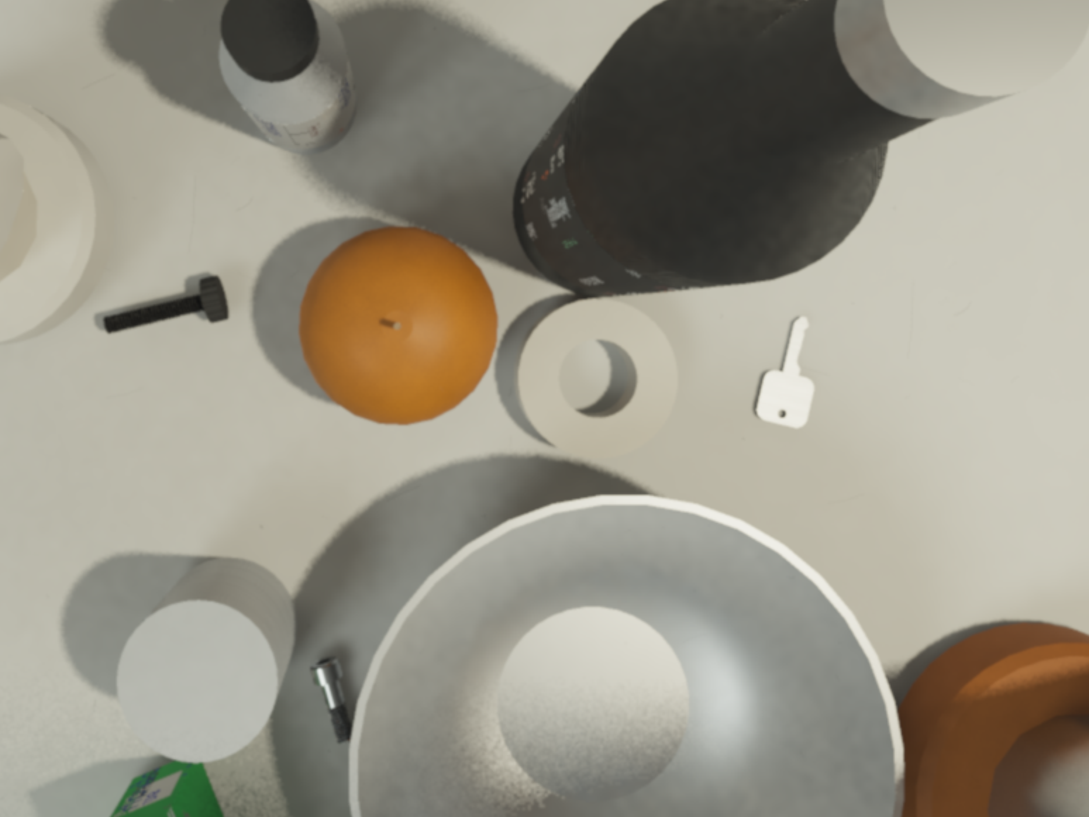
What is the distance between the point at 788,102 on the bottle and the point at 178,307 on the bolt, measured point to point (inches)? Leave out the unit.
11.7
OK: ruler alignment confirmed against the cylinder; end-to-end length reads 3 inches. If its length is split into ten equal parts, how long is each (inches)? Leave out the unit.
0.3
